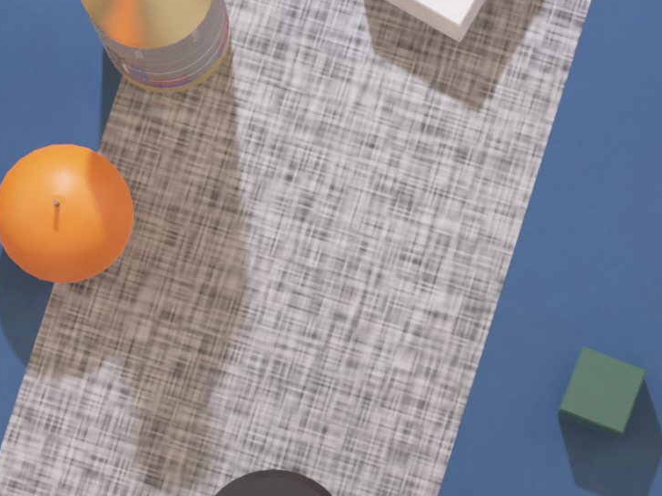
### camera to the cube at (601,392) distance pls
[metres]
Approx. 1.86 m.

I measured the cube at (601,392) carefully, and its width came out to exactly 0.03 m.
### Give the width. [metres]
0.03 m.

